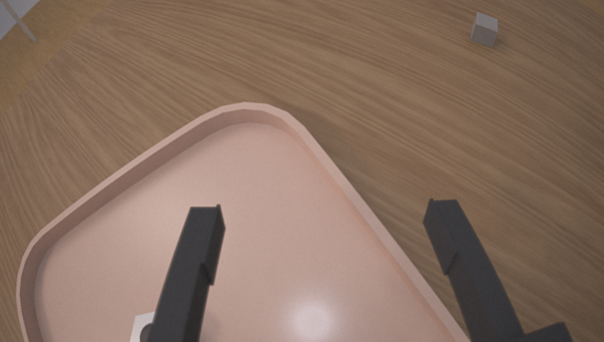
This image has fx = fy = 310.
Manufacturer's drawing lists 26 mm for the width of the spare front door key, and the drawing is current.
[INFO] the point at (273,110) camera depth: 198 mm
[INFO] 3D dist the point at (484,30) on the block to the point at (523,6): 121 mm
